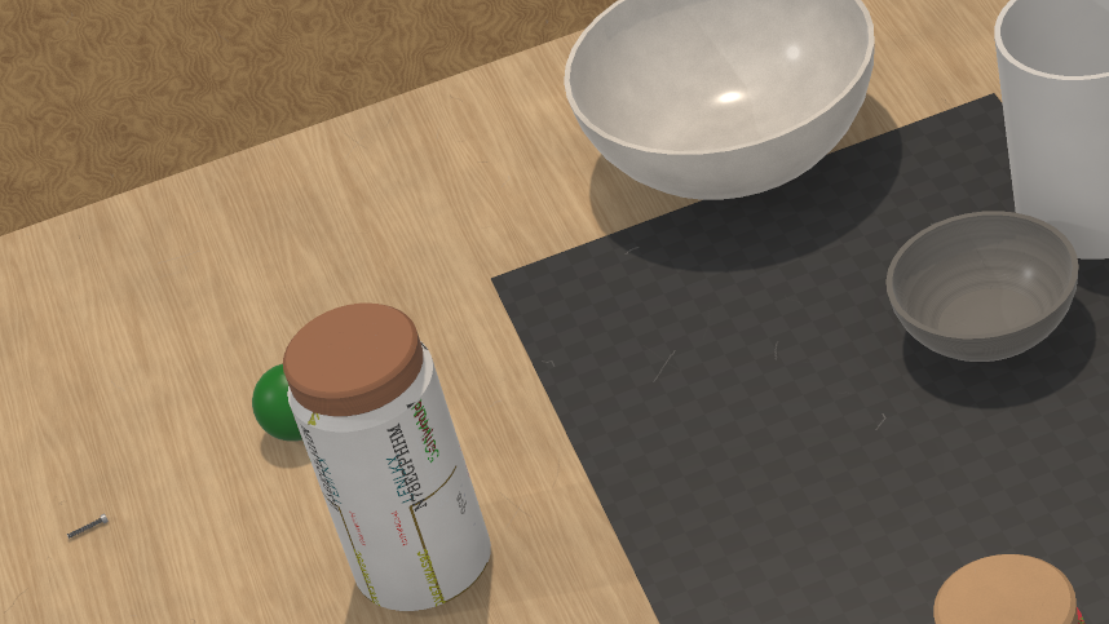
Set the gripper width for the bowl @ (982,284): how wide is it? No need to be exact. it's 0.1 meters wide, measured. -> 0.1 meters
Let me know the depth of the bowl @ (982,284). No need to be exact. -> ~1.6 meters
